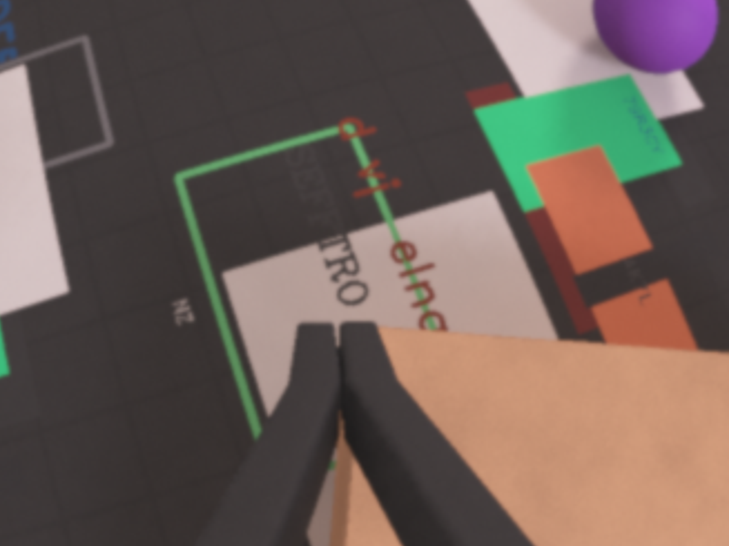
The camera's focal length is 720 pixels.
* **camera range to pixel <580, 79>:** 35.8 cm.
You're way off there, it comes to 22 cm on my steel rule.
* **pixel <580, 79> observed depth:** 22 cm.
